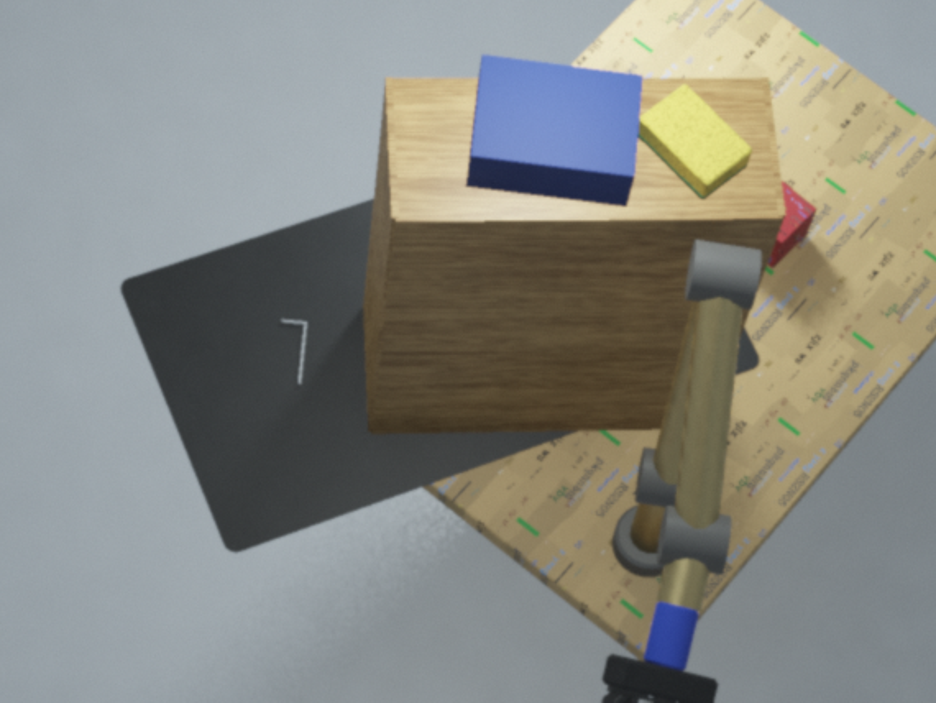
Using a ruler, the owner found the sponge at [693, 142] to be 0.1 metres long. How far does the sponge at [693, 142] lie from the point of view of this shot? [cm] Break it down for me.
Real size = 10.0 cm (from the question)
Opposite edges: (656, 105), (731, 178)
Size in pixels = sqrt((731 - 656)^2 + (178 - 105)^2) = 105 px
Focal length ≈ 2750 px
Depth = focal length * real size / size in pixels = 2750 * 10.0 / 105 = 261.9 cm
